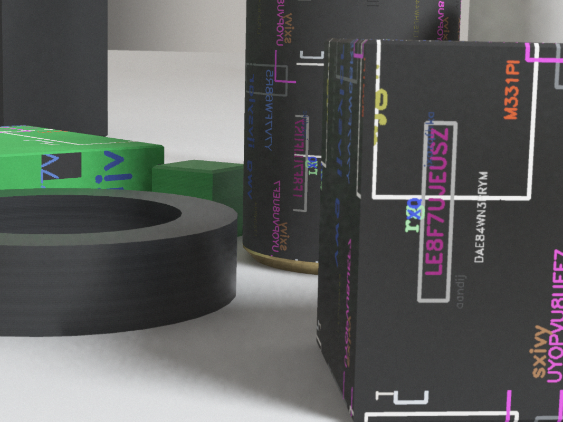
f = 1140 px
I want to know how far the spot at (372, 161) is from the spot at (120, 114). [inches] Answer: 34.7 inches.
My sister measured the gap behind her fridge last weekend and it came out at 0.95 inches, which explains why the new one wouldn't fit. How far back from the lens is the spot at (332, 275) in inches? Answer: 10.5 inches.
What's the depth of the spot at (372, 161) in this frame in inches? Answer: 8.9 inches.
